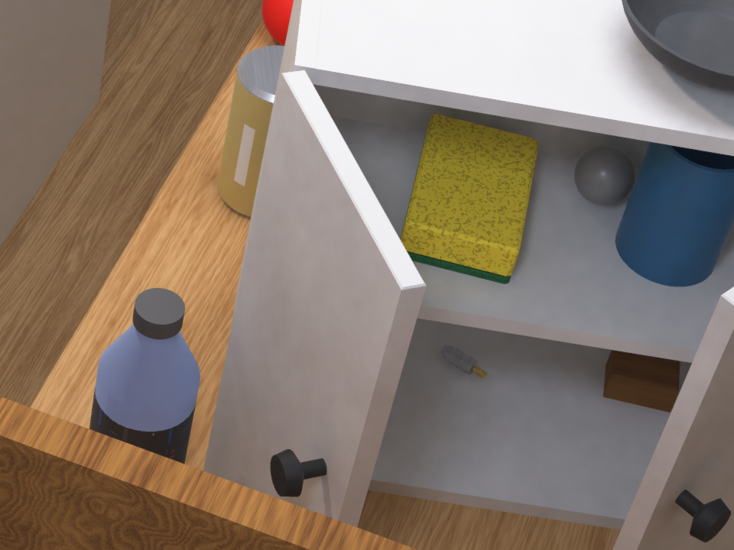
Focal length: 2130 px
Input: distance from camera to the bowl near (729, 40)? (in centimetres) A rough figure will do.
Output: 127 cm
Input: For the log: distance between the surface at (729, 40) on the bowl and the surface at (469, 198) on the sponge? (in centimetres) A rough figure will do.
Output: 19 cm
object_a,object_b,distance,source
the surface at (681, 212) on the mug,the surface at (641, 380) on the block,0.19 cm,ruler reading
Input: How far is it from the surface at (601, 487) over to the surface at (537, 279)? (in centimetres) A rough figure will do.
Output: 19 cm
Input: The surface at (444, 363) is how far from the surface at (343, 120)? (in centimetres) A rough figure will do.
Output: 21 cm
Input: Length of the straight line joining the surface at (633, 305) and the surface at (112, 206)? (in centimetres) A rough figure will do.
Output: 142 cm
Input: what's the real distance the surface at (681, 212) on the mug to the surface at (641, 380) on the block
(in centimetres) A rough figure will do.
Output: That 0.19 cm doesn't fit this picture. I'd estimate 22 cm.
